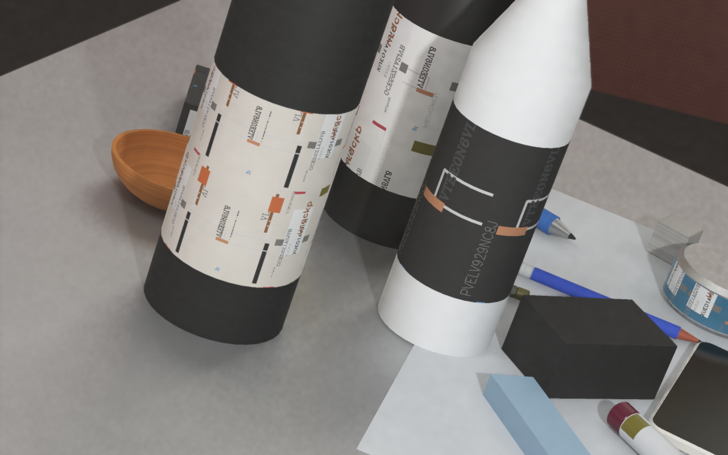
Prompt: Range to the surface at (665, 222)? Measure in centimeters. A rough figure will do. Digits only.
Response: 152

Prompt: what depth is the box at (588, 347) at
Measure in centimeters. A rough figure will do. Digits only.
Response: 126

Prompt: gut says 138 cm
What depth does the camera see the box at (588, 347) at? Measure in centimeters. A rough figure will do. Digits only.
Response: 126

